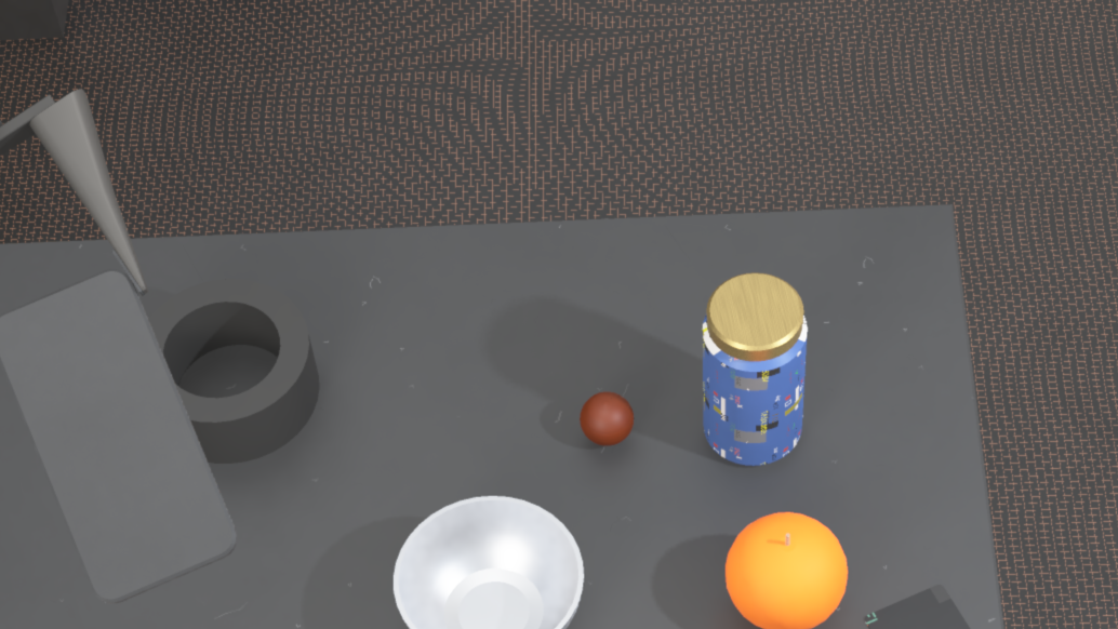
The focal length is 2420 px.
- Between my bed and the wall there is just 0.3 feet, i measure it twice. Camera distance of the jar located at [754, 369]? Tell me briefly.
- 4.7 feet or so.
